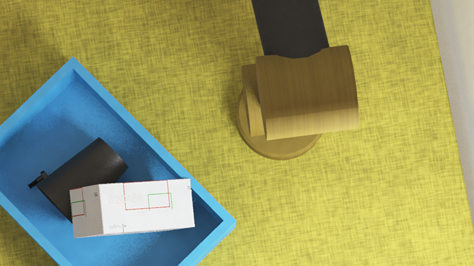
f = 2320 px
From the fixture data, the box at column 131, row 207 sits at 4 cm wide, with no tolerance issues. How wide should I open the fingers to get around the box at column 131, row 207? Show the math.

Physical span ≈ 4.0 cm (your figure)
No estimate is needed, so the answer is 4.0 cm.
